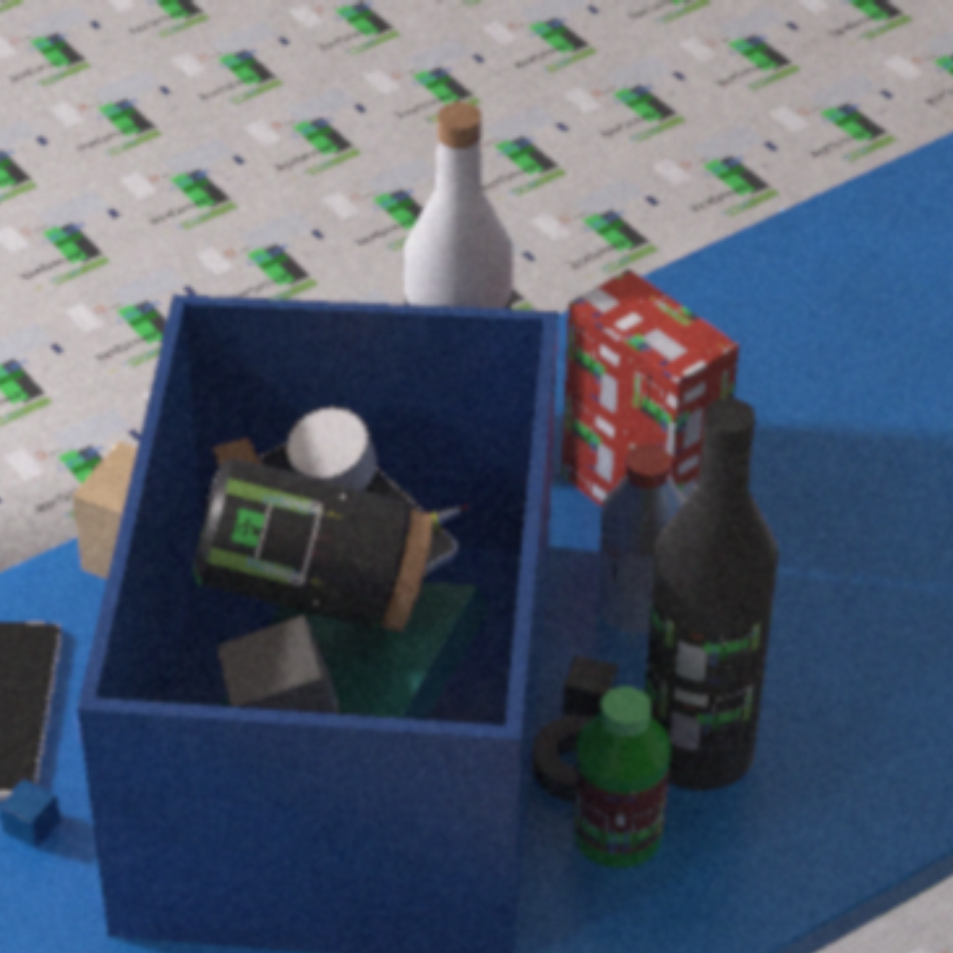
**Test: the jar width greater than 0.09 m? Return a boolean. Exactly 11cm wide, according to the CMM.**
True

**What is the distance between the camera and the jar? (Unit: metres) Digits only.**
2.39

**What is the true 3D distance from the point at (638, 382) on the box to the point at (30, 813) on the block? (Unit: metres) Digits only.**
0.68

